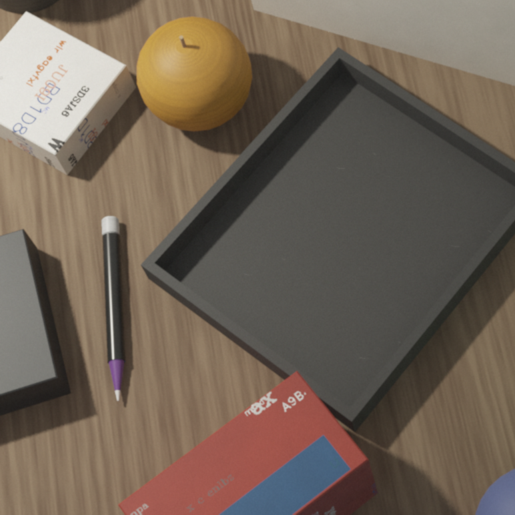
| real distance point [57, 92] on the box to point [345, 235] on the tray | 20.7 centimeters |
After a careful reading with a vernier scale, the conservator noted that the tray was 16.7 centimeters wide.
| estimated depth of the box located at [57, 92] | 89.3 centimeters |
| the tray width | 16.7 centimeters |
